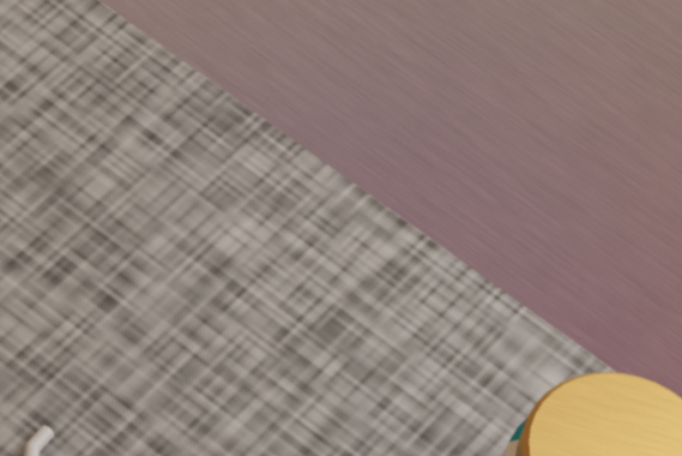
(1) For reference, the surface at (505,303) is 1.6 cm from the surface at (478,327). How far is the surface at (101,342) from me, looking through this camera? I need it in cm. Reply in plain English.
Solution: The camera sees the surface at (101,342) at a depth of 117.4 cm.
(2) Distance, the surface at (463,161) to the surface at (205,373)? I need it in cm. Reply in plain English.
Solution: Measured in 3D, the distance from the surface at (463,161) to the surface at (205,373) is 121.5 cm.
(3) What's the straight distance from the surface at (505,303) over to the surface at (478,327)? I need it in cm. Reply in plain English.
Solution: Going straight from the surface at (505,303) to the surface at (478,327) covers 1.6 cm.
